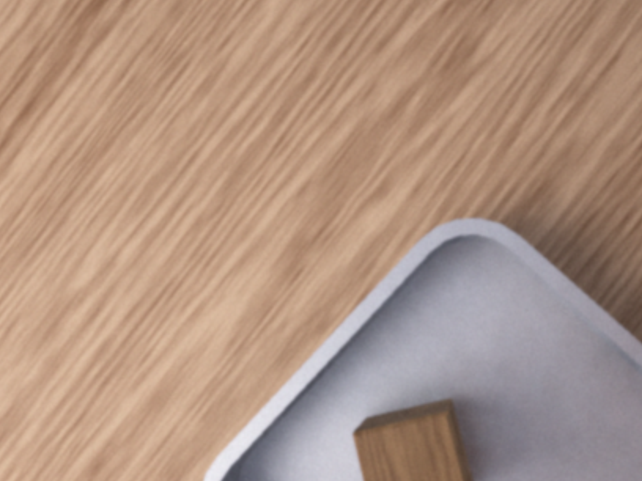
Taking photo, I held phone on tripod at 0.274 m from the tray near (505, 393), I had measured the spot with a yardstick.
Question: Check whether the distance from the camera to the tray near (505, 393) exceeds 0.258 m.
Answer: yep

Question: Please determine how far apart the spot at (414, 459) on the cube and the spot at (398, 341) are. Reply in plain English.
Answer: A straight line from the spot at (414, 459) on the cube to the spot at (398, 341) would be 0.056 m long.

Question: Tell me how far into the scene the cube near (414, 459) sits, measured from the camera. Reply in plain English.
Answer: The depth at the cube near (414, 459) is 0.244 m.

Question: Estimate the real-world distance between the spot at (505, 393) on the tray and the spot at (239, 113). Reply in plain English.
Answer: Straight-line distance, the spot at (505, 393) on the tray to the spot at (239, 113): 0.174 m.

